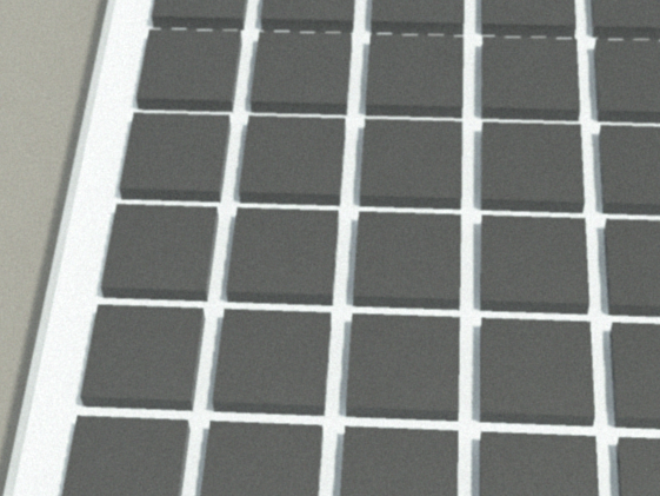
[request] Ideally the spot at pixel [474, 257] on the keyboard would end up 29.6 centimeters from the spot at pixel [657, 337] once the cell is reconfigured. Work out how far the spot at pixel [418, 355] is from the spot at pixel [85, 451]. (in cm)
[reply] 4.9 centimeters.
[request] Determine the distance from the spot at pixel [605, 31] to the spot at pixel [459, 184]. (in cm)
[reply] 4.3 centimeters.
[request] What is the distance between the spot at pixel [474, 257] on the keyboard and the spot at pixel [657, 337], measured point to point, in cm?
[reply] 3.1 centimeters.
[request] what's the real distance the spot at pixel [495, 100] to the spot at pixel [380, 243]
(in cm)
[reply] 3.4 centimeters.
